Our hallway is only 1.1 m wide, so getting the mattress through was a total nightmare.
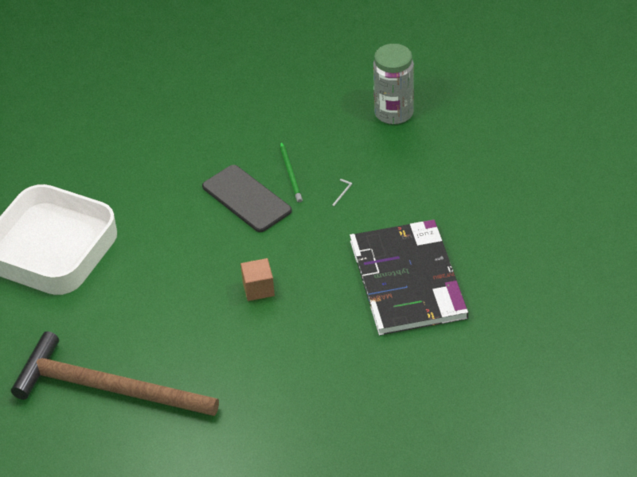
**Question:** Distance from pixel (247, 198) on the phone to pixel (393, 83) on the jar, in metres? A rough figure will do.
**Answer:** About 0.3 m, straight-line.

